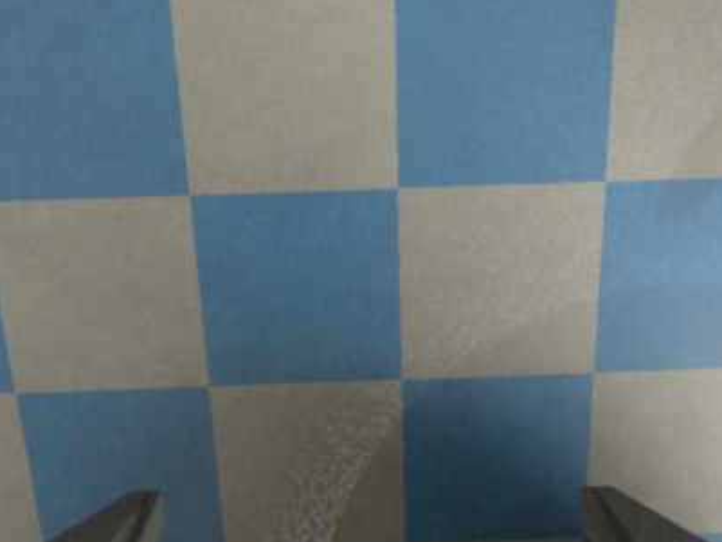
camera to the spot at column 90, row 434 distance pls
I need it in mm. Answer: Looks like 167 mm.
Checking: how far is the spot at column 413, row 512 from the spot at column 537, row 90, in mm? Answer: It comes to 88 mm.
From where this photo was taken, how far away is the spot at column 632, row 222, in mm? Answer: Approximately 155 mm.
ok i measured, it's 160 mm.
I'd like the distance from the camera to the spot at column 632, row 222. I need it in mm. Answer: The answer is 160 mm.
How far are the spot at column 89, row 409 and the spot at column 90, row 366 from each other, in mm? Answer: 10 mm
